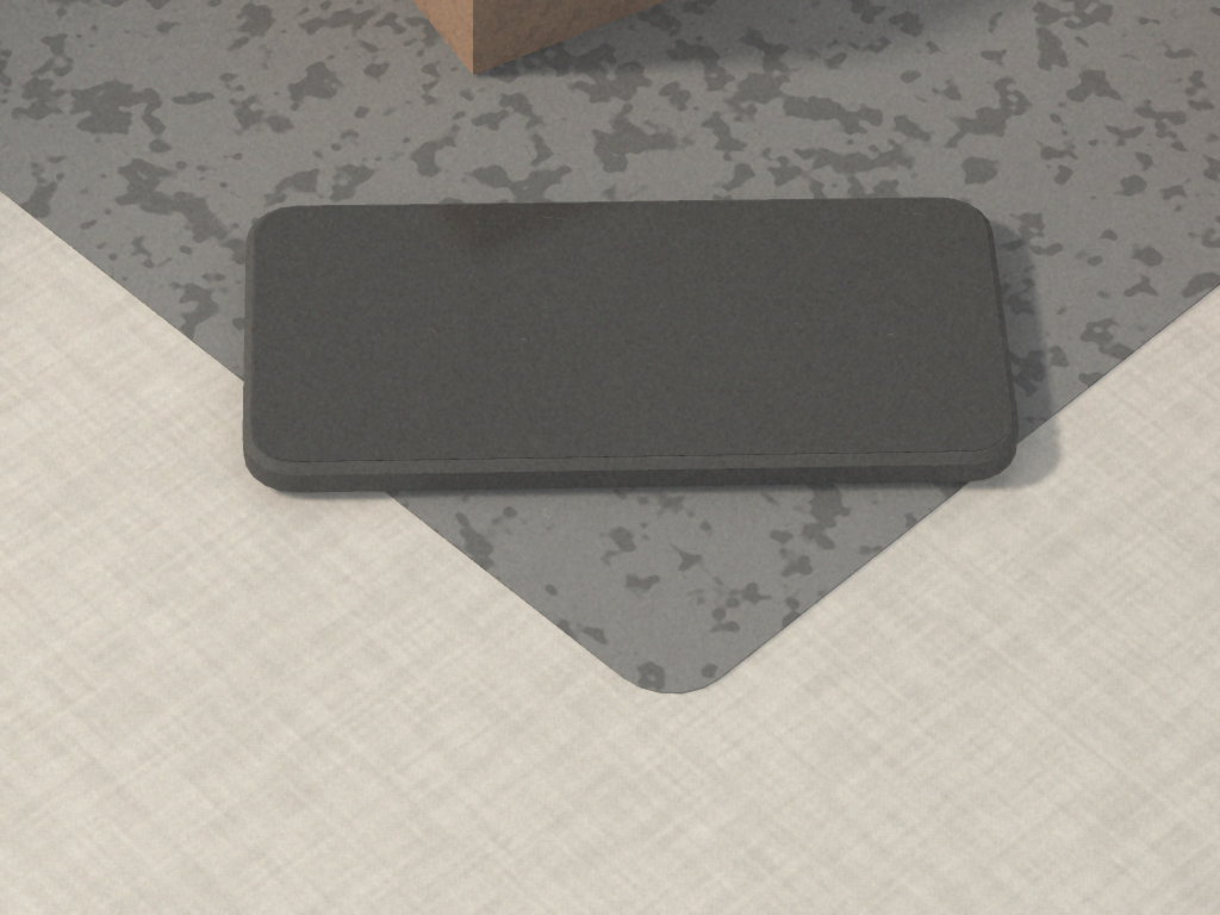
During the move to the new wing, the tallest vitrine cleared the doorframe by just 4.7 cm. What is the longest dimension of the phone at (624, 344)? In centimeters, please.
14.8
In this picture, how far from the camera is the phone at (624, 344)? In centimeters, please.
88.1
